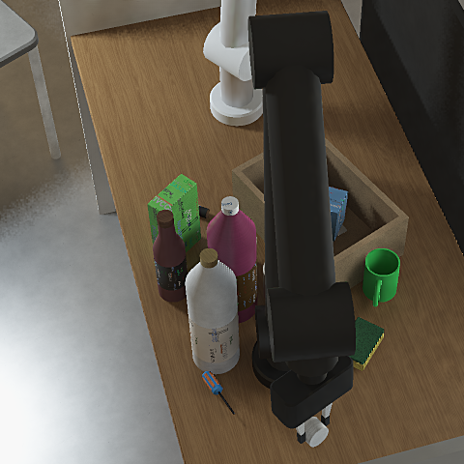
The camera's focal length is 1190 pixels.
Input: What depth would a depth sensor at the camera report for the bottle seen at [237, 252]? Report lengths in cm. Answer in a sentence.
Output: Its depth is about 208 cm.
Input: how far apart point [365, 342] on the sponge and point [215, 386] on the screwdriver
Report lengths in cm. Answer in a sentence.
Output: It comes to 29 cm.
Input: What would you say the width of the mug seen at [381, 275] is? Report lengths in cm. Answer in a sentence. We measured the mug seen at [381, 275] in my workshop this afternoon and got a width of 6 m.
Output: 6 m can't be right. It looks like about 6 cm.
